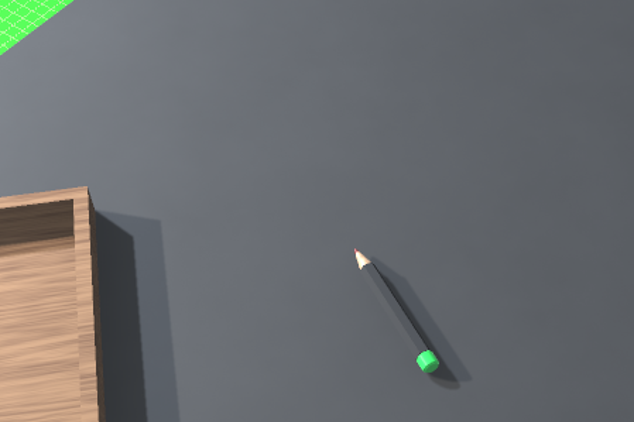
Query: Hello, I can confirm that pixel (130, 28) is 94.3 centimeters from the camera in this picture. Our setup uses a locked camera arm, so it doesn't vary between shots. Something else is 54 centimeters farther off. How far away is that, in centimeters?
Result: 148.3 centimeters
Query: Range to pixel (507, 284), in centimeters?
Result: 76 centimeters
